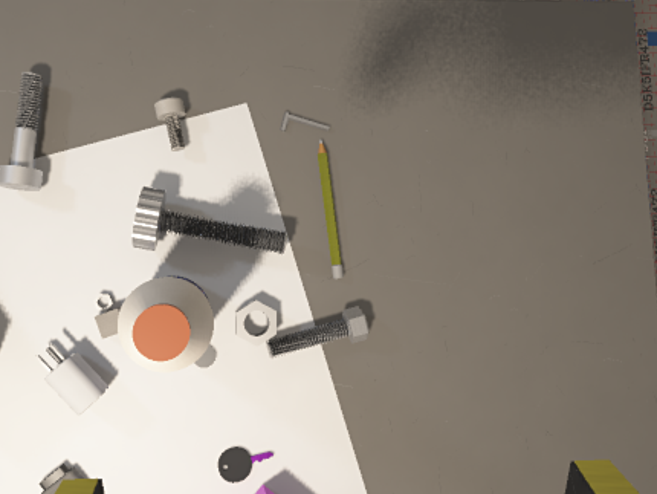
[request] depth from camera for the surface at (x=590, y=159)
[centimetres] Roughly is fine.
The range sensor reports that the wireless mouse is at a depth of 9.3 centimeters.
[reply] 56 centimeters
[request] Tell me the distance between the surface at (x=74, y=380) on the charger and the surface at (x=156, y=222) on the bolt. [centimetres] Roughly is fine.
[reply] 13 centimeters
